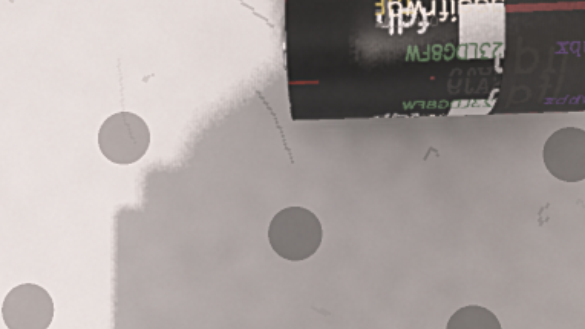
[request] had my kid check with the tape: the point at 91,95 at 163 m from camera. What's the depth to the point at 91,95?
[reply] It looks closer to 163 mm, so I'd double-check that 163 m.
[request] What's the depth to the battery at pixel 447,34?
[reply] Roughly 126 mm.
